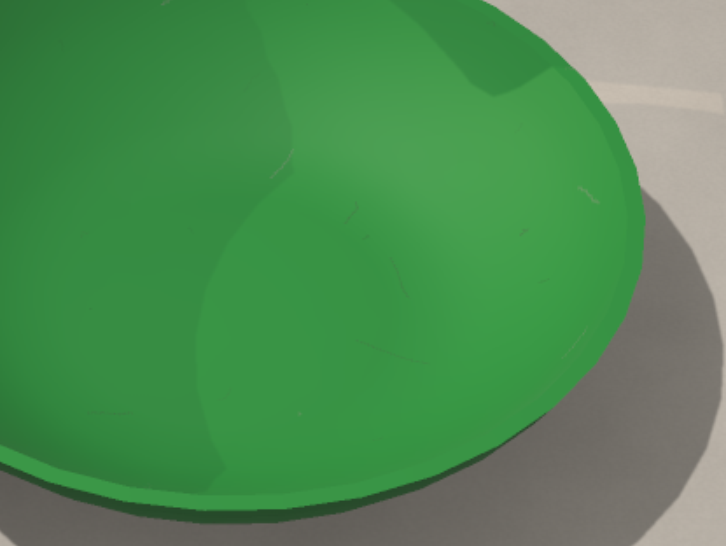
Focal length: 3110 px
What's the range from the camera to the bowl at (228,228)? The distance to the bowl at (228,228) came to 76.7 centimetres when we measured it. 76.7 centimetres
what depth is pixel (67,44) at 78.1 centimetres
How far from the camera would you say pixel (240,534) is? 70.4 centimetres
